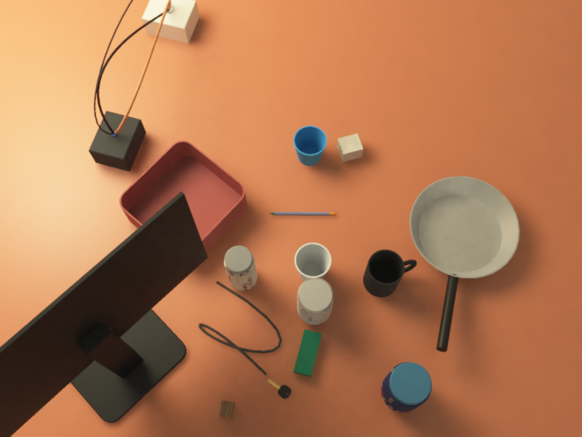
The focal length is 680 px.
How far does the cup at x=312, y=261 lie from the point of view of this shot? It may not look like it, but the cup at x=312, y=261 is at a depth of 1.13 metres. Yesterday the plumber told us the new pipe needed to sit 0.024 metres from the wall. 1.13 metres
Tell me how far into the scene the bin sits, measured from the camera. 1.18 metres
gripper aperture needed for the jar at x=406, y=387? 0.06 metres
